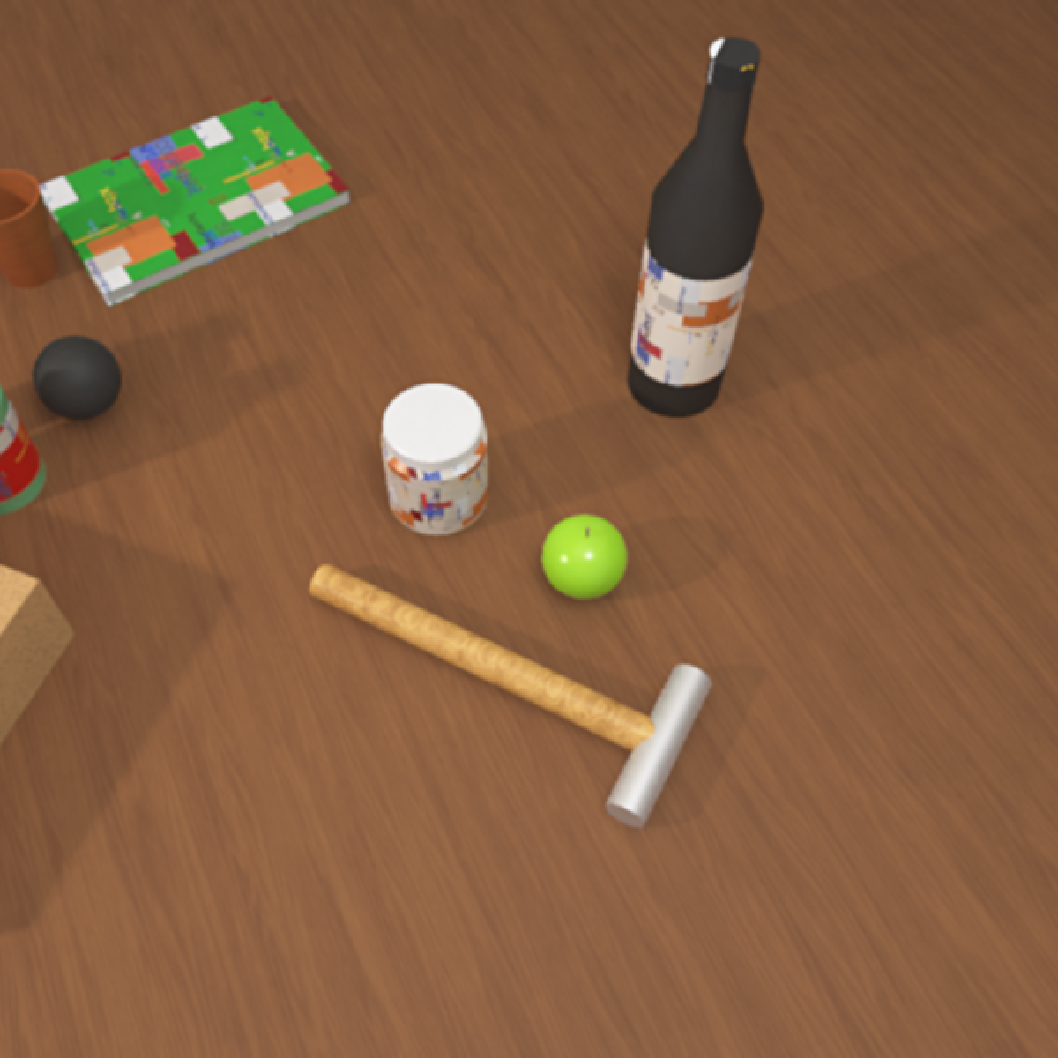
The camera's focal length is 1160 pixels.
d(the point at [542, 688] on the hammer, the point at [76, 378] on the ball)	427 mm.
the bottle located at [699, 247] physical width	73 mm.
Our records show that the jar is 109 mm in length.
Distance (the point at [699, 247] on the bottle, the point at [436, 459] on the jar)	226 mm.
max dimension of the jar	109 mm.
